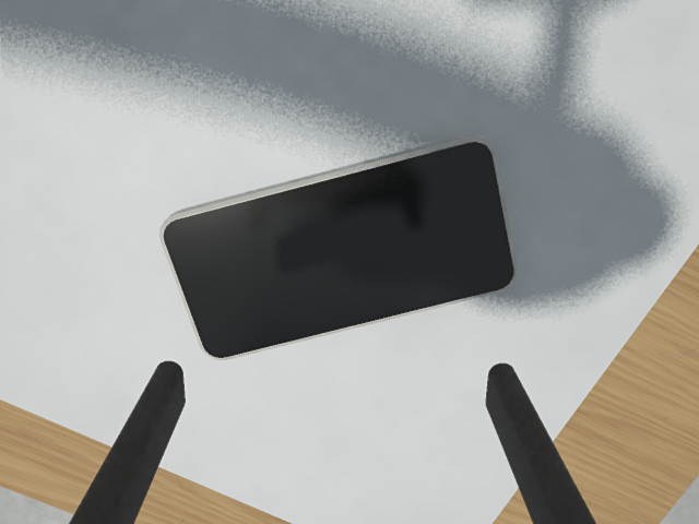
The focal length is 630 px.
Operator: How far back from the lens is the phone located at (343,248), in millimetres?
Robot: 264
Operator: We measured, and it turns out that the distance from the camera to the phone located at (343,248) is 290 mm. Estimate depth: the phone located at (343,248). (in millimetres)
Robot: 290
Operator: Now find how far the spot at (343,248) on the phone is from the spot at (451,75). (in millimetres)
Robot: 90
